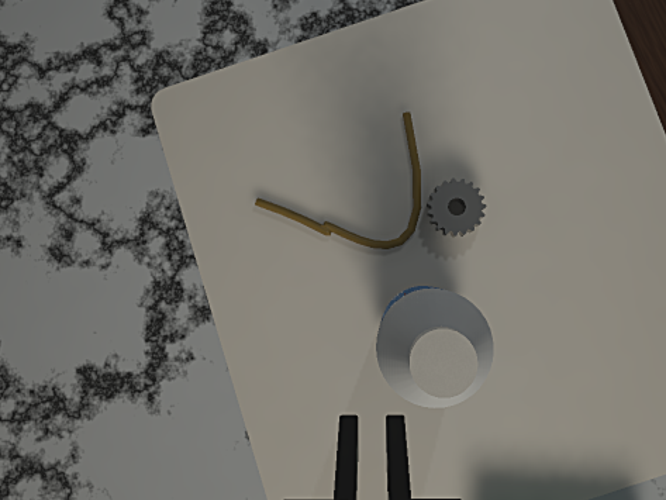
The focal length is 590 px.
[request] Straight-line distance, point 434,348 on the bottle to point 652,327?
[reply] 25.9 centimetres
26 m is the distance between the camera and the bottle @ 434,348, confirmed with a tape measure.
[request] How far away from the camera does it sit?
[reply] About 26.1 centimetres, going by the photo. Is 26 m a typo?
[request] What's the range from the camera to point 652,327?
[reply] 43.2 centimetres
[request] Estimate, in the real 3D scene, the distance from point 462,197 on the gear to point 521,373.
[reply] 13.9 centimetres
